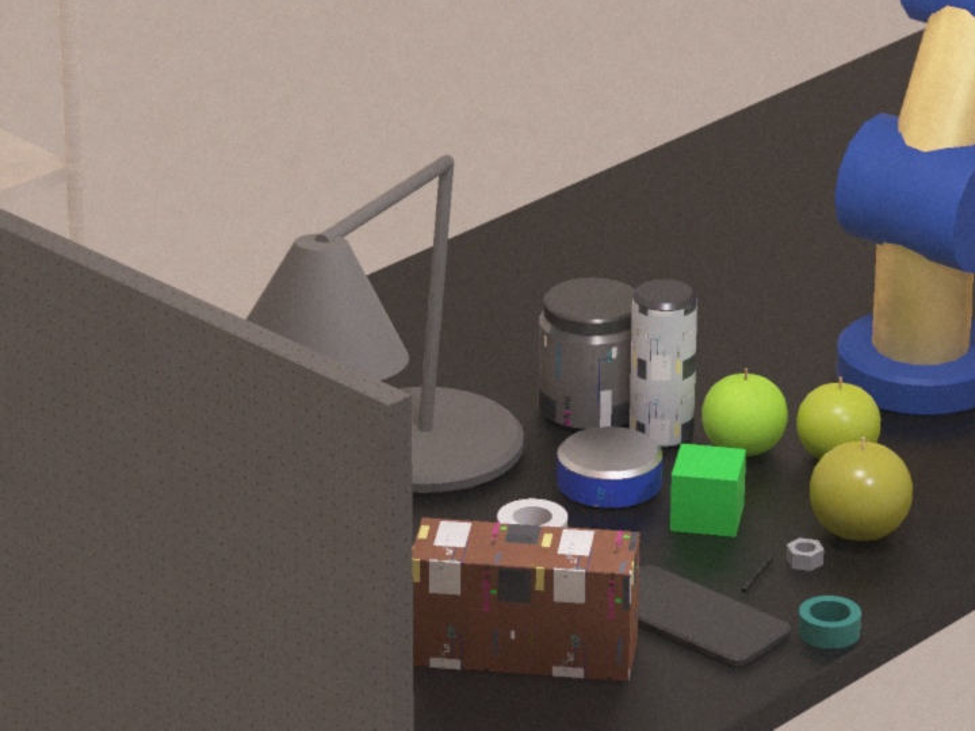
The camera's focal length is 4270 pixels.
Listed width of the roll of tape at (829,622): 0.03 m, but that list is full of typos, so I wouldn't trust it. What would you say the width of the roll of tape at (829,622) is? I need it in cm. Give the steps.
Distance ≈ 324.6 cm
Edge pixels: (799, 622), (860, 622)
Span in pixels = 860 − 799 = 61 px
Real span = distance × span in pixels ÷ focal length = 324.6 × 61 ÷ 4270 = 4.6 cm
